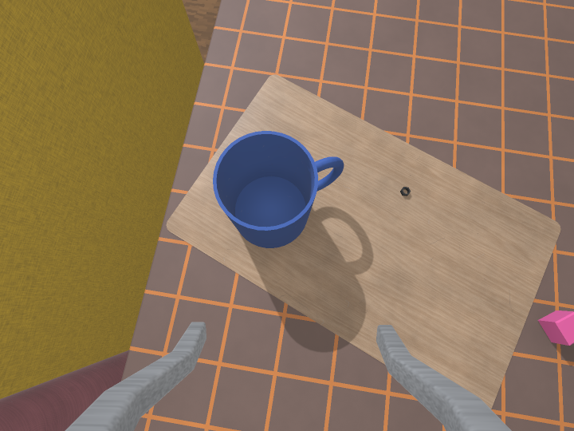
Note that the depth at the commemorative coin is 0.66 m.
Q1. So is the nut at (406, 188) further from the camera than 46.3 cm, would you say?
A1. no

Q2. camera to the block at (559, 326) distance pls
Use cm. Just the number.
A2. 31.6

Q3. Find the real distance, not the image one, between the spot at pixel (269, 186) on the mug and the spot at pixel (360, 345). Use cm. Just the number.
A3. 20.1

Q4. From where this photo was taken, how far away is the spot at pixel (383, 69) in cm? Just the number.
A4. 41.3

